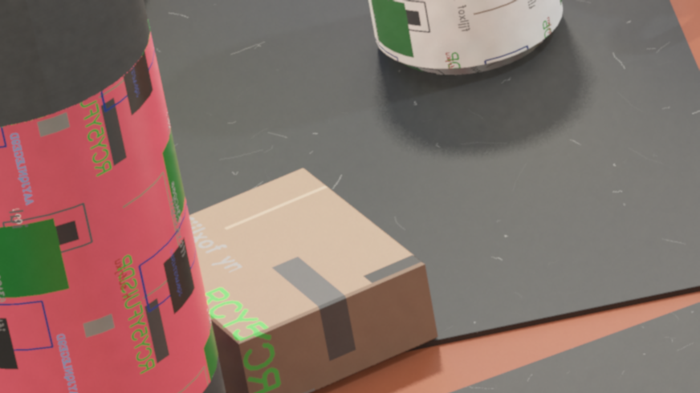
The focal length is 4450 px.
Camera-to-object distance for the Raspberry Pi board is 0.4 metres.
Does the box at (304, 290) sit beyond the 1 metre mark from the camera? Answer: yes
